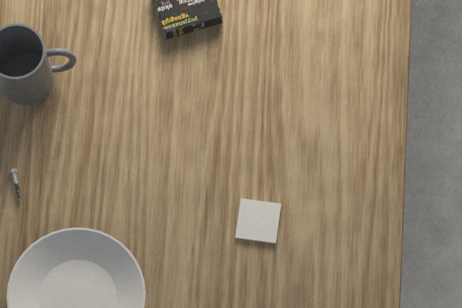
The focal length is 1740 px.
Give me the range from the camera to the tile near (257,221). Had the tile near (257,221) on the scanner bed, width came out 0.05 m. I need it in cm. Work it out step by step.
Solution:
Physical size: about 5.0 cm (from the question)
Edges: (238, 218), (277, 223)
Size in pixels = sqrt((277 - 238)^2 + (223 - 218)^2) = 39 px
Distance = focal length * physical size / size in pixels = 1740 * 5.0 / 39 = 223.1 cm
